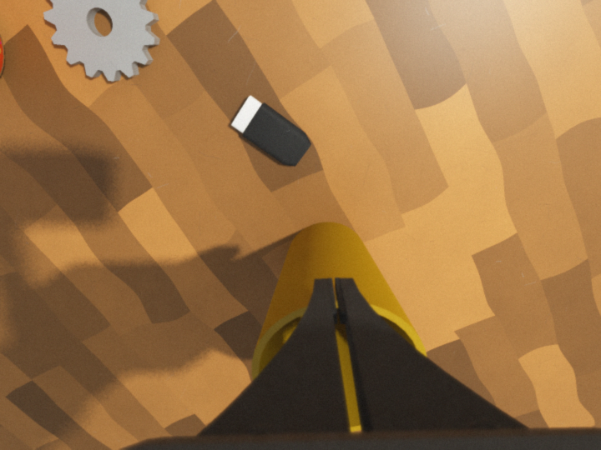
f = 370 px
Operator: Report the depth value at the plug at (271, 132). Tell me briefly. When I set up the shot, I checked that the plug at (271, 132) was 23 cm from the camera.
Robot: No need to estimate: it's 23 cm.
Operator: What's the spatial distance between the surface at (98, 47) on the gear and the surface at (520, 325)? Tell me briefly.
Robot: 36 cm
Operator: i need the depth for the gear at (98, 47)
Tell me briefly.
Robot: The depth is 21 cm.
